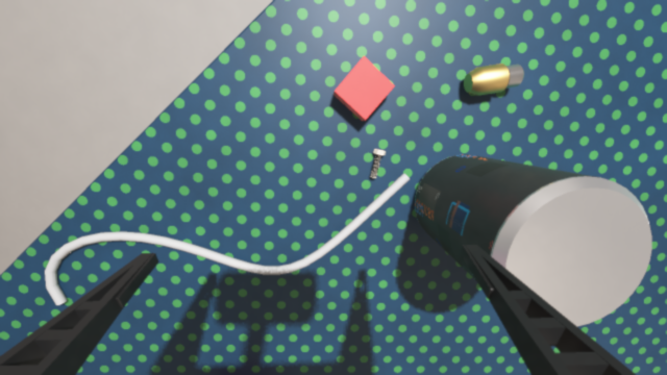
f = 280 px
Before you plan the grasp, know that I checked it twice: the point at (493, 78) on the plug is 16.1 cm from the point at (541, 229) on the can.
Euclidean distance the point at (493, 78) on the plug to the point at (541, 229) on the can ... 16.1 cm
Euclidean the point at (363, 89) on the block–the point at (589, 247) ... 19.7 cm
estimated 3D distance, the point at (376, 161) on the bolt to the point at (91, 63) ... 134.9 cm
